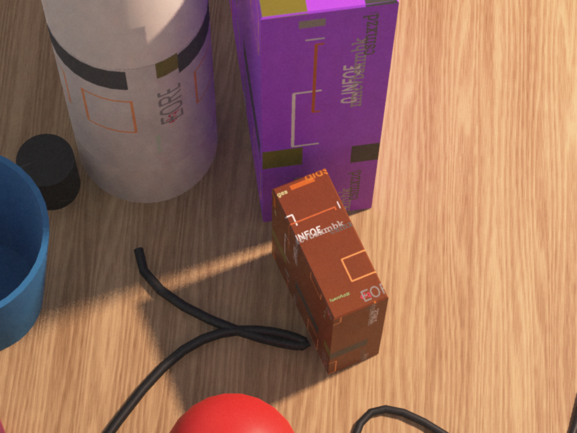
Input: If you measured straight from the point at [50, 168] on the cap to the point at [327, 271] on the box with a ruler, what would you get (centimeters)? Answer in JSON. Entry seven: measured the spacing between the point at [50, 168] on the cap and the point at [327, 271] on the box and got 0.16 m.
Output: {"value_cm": 16}
